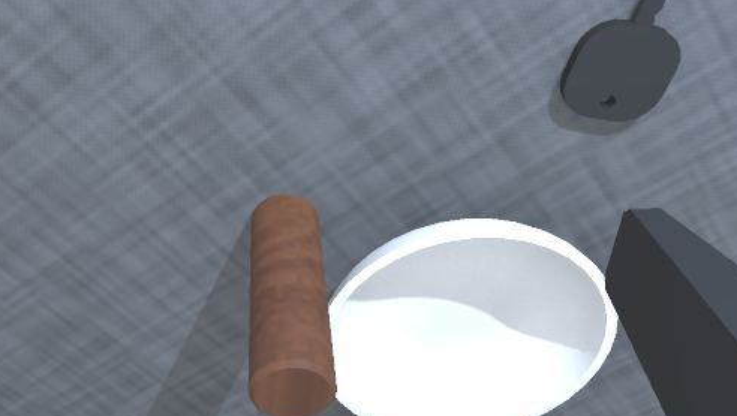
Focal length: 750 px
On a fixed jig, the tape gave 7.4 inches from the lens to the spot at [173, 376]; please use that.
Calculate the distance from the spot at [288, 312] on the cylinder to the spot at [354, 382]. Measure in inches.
2.1

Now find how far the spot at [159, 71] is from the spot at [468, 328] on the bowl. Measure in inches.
3.8

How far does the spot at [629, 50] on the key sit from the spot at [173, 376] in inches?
5.1

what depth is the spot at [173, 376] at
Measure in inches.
7.4

